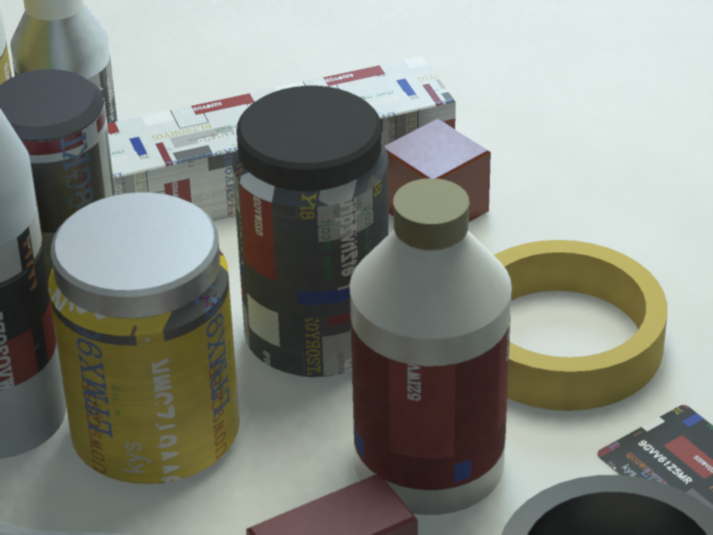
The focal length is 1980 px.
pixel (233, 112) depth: 102 centimeters.
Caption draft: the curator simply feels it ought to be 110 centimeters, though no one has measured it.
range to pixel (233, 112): 102 centimeters.
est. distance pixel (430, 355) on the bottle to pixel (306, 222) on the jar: 10 centimeters.
